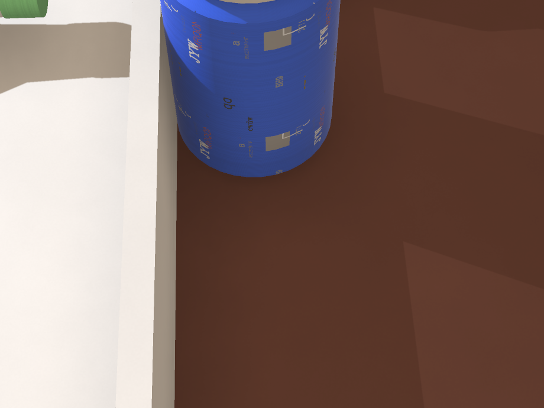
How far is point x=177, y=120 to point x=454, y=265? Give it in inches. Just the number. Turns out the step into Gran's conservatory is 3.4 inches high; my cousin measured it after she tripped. 5.2
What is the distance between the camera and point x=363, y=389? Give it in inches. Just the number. 15
